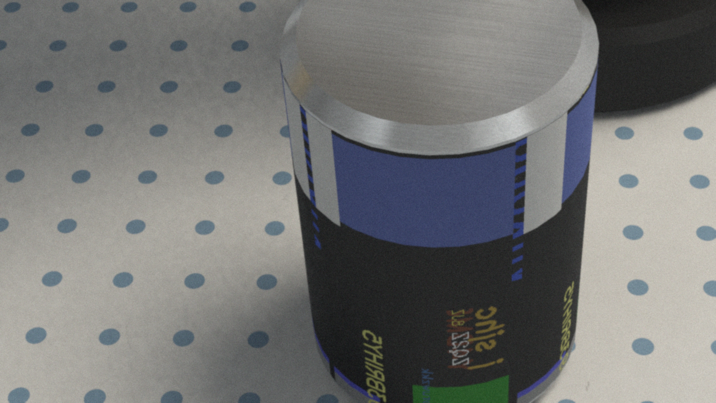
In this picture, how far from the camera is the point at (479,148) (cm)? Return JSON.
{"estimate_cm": 31.1}

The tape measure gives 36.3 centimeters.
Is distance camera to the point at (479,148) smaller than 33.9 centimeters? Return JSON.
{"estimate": false}

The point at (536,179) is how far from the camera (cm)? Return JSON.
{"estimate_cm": 38}

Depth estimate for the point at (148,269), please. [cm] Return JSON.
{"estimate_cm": 50.7}

